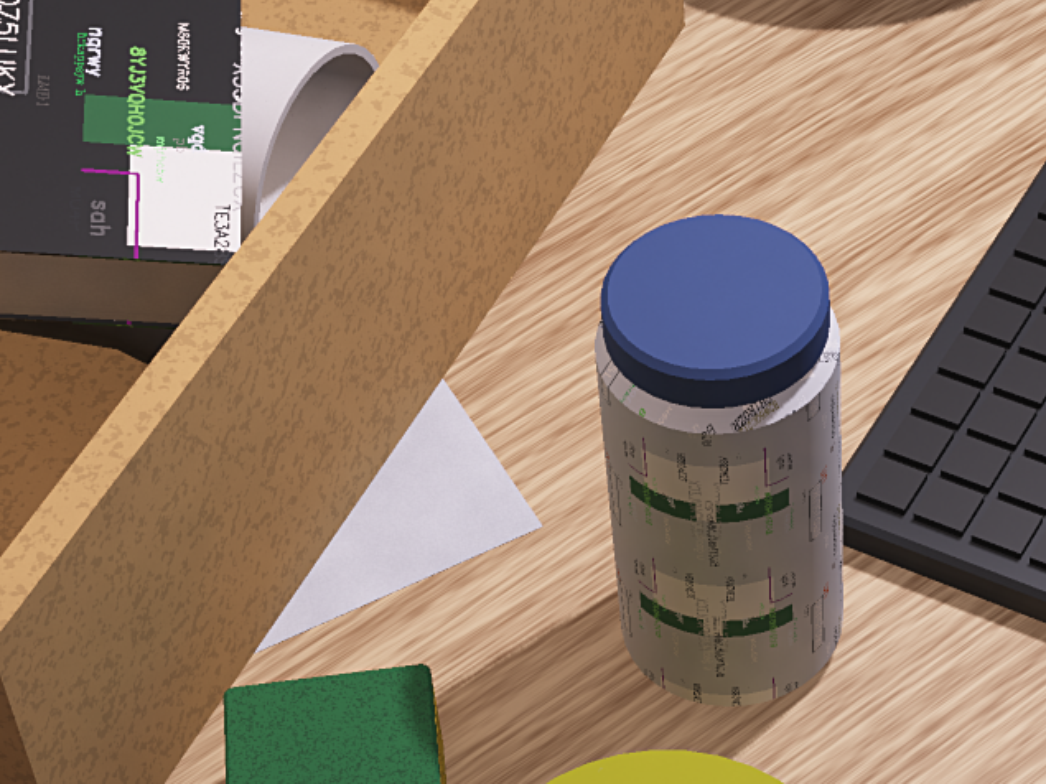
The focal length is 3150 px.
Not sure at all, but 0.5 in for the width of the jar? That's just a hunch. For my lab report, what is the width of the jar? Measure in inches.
About 2.5 in

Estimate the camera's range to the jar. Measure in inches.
About 32.6 in

